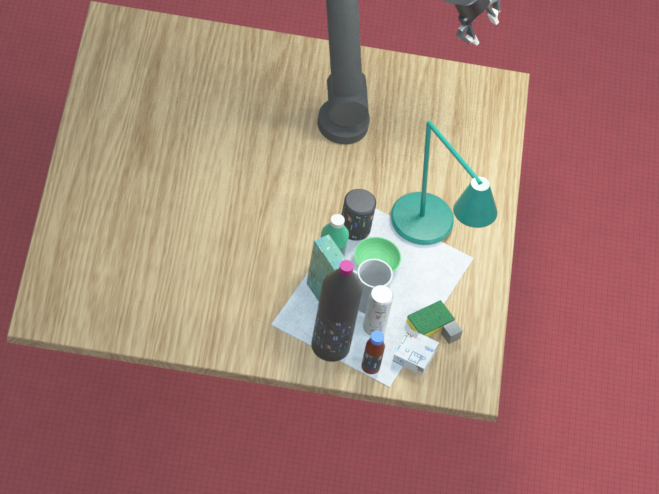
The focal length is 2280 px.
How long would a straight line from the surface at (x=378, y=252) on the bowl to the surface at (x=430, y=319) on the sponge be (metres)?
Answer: 0.22
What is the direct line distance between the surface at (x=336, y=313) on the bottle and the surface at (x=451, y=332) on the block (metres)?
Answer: 0.33
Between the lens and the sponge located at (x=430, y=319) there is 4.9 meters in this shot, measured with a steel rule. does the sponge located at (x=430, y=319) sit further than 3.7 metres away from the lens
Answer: Yep
